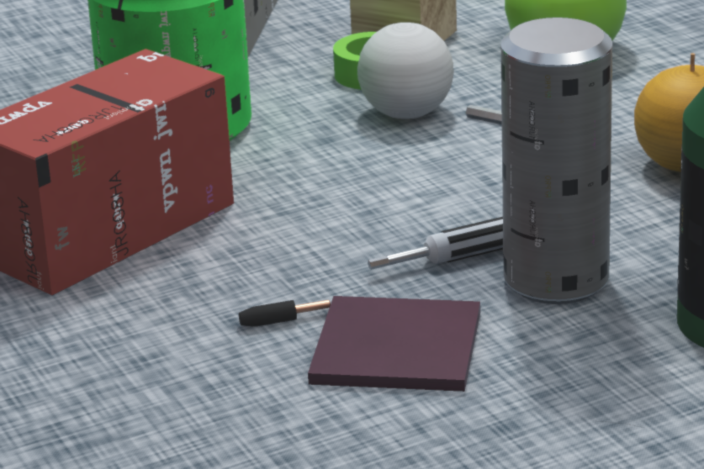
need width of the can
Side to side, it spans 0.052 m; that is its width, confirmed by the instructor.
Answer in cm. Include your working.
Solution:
True size ≈ 5.2 cm, as given
Answer: 5.2 cm
